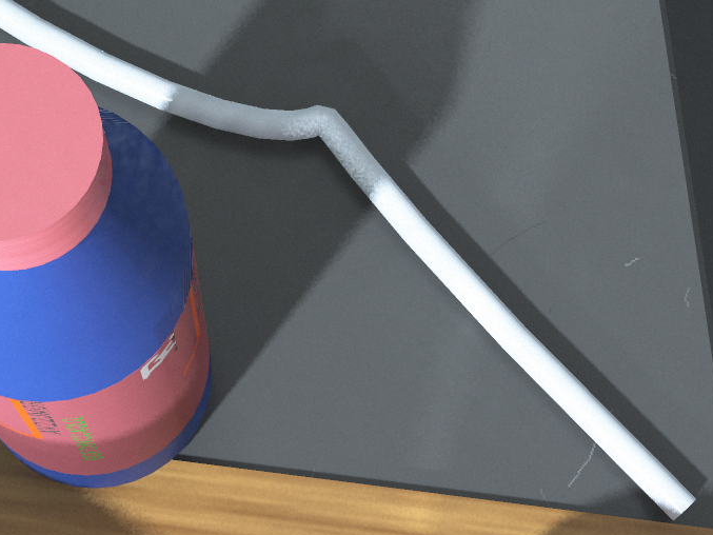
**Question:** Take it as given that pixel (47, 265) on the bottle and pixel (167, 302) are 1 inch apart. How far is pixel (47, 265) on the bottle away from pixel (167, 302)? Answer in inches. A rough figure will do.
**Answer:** 1 inch

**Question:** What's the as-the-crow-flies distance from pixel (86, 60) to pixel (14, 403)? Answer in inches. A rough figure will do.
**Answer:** ~4 inches

